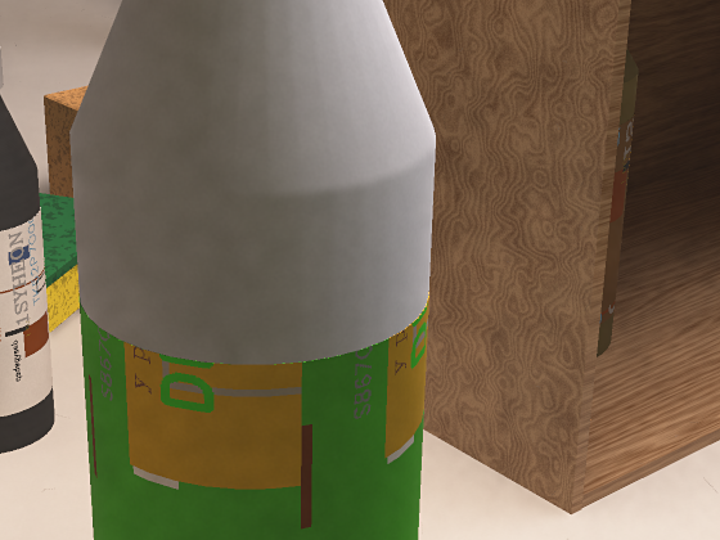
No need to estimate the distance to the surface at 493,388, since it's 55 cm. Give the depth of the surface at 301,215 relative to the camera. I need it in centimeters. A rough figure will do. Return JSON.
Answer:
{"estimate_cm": 30}
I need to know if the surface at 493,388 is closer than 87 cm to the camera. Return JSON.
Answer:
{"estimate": true}
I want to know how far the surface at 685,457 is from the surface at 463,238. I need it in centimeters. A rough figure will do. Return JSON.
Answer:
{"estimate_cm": 12}
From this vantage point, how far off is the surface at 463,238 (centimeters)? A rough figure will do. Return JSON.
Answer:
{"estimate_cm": 54}
